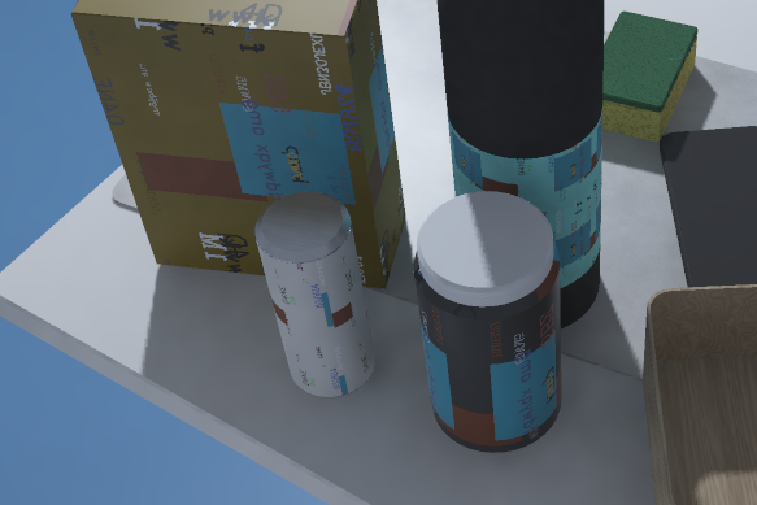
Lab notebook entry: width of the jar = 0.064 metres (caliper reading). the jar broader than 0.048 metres Yes
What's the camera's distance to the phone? 0.821 metres
